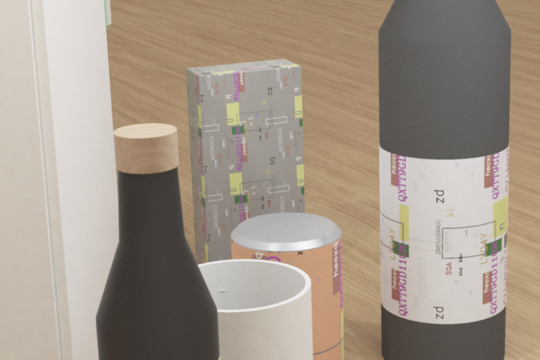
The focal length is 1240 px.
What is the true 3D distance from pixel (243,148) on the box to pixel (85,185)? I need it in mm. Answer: Approx. 203 mm
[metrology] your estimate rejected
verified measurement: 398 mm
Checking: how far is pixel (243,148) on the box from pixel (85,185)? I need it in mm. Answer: 398 mm
